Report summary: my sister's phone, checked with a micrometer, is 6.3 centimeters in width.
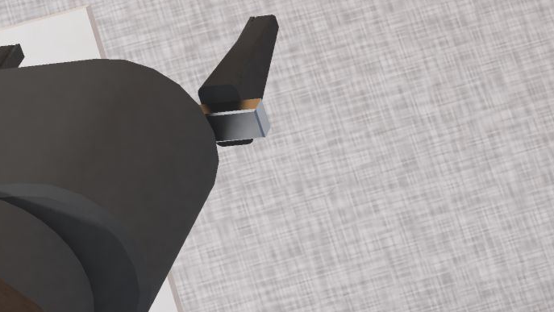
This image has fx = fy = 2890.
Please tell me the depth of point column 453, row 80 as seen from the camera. 174 centimeters
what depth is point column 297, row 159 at 172.1 centimeters
